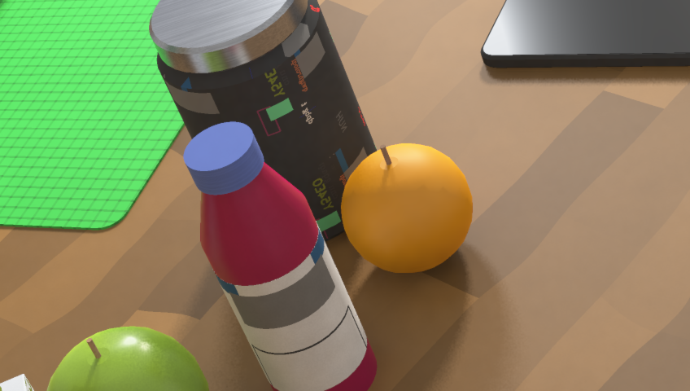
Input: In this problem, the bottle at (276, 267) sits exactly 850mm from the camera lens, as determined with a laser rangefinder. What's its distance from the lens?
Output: 850mm.
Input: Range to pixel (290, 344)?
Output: Roughly 879mm.
